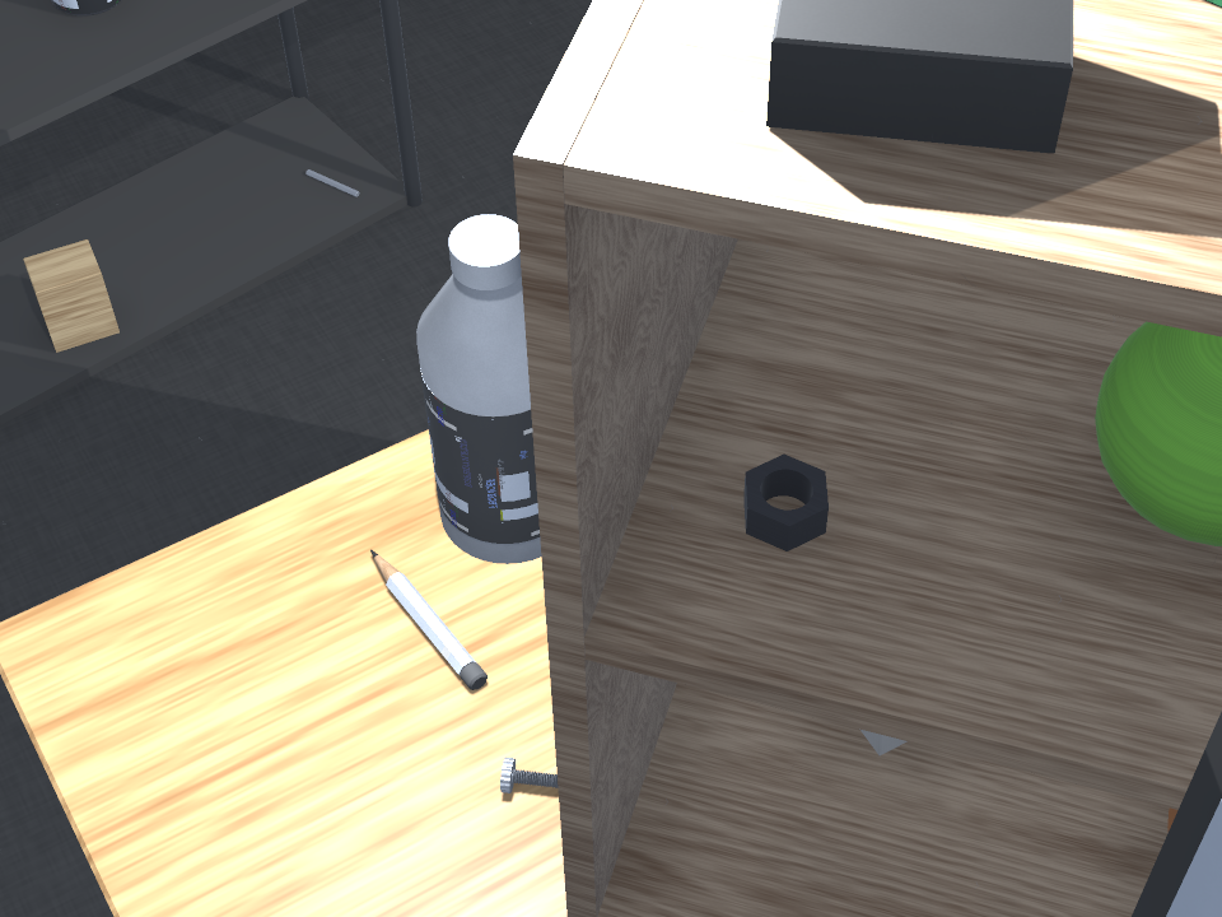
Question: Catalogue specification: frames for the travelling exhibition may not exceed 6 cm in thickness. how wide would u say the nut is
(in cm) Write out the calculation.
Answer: Distance ≈ 59.1 cm
Edges: (744, 503), (828, 503)
Apparent size = 828 − 744 = 84 px
Focal length ≈ 1870 px
True size = distance × apparent size / focal length = 59.1 × 84 / 1870 = 2.7 cm
